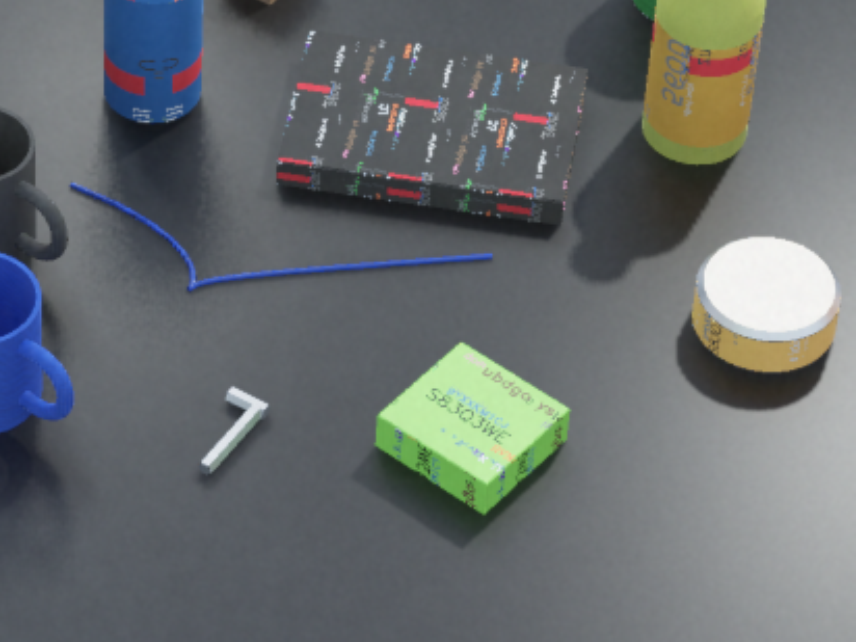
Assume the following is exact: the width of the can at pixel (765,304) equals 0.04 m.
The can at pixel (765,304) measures 0.04 m across.
